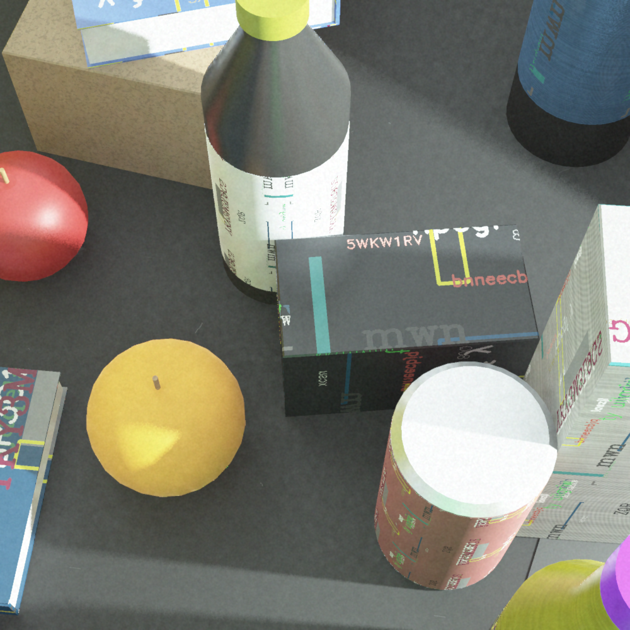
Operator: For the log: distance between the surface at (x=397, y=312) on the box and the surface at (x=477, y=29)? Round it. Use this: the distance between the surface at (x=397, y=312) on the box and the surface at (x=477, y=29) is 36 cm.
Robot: 36 cm
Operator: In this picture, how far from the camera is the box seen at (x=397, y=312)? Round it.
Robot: Around 69 cm
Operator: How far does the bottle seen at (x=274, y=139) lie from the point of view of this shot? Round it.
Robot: Around 63 cm
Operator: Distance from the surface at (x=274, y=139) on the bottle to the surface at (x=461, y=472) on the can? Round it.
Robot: Around 22 cm
